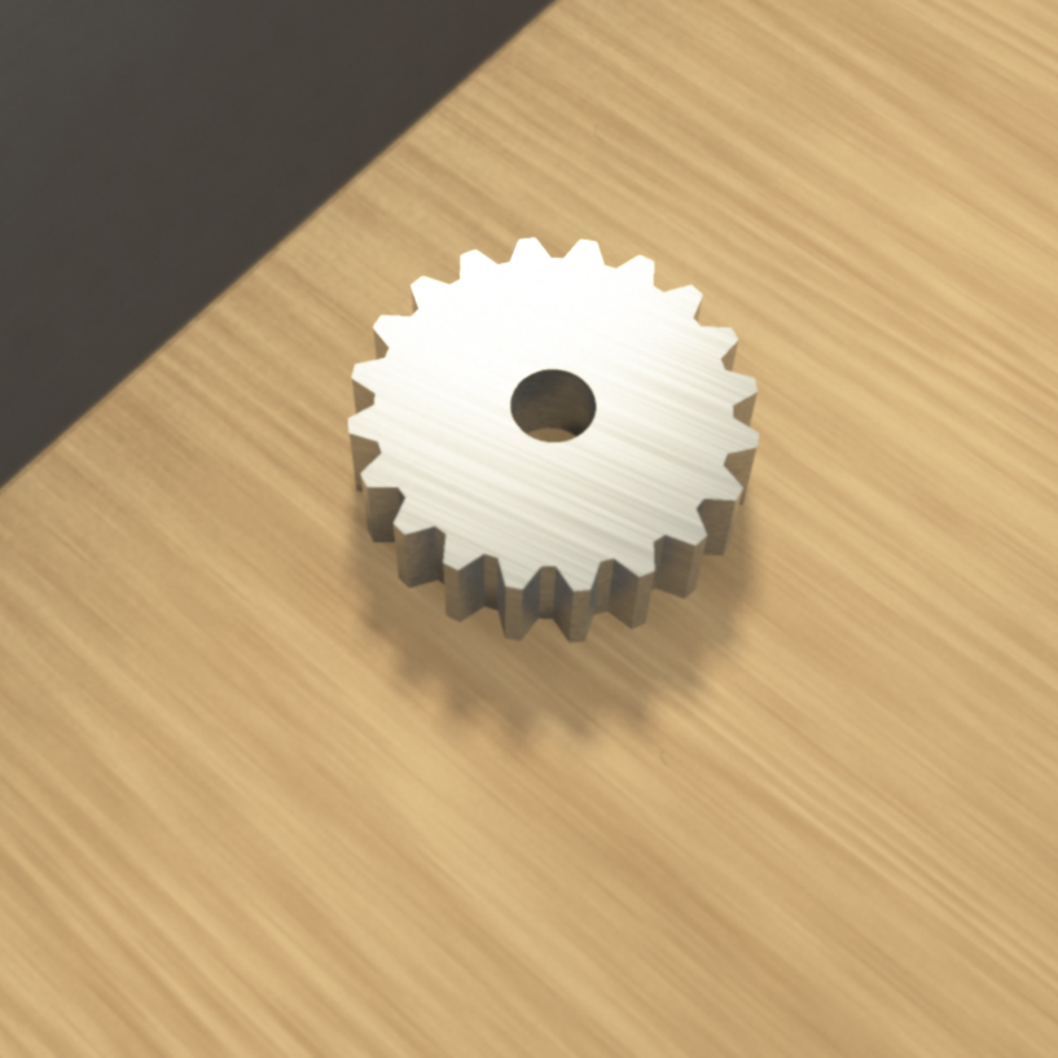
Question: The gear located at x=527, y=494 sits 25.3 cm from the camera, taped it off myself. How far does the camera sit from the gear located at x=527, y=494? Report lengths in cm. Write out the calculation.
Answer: Distance = 25.3 cm (your figure)
So the depth is 25.3 cm.
